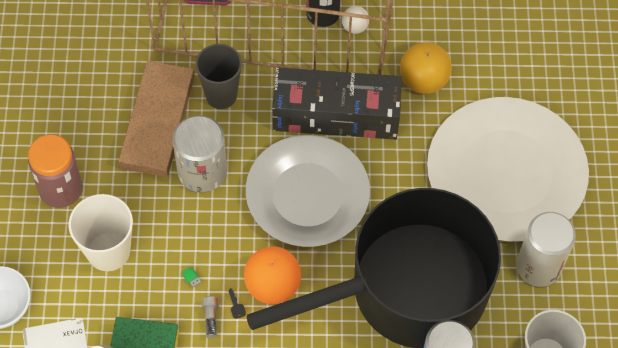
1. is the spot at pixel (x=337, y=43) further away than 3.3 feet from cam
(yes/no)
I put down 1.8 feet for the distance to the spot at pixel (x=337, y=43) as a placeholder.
Yes
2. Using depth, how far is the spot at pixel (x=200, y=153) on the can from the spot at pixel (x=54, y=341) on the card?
~1.1 feet
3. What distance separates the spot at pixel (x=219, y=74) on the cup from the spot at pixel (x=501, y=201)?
~1.5 feet
